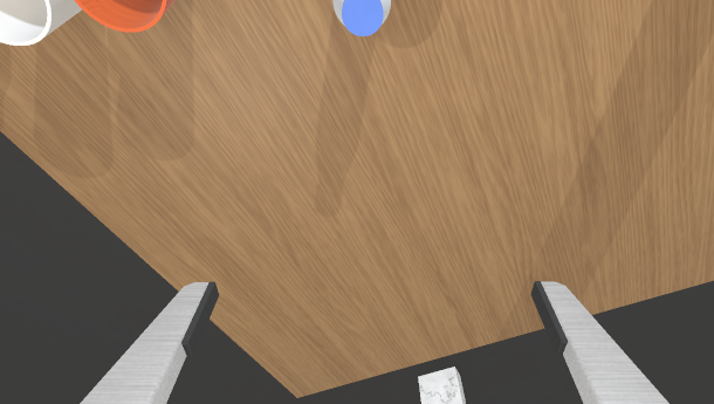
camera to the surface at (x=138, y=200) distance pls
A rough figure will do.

58 cm

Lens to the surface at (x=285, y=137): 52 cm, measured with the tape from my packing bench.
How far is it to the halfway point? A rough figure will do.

26 cm

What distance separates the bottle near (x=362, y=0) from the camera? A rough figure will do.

29 cm

